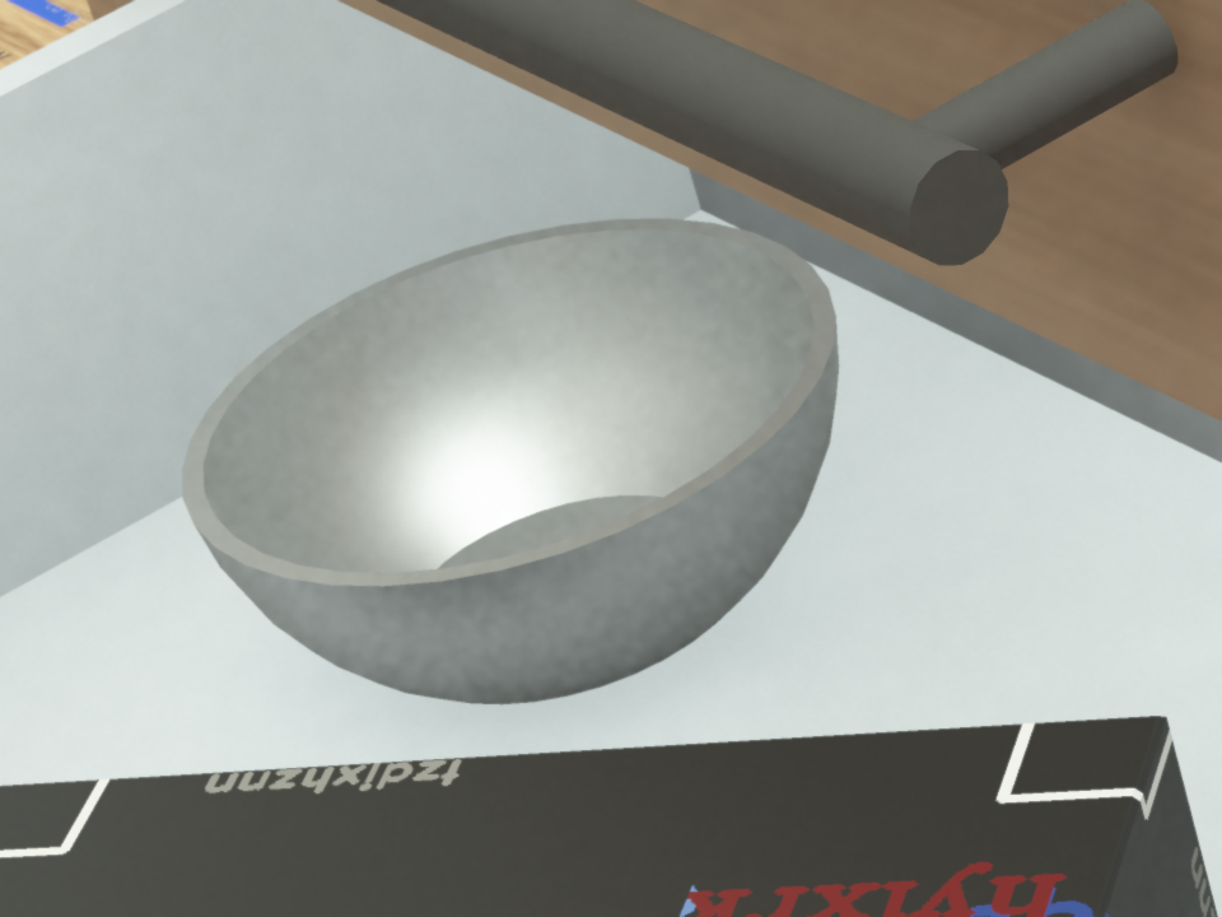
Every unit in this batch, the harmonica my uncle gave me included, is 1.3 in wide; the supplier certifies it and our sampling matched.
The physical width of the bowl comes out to 3.3 in.
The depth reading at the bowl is 29.5 in.
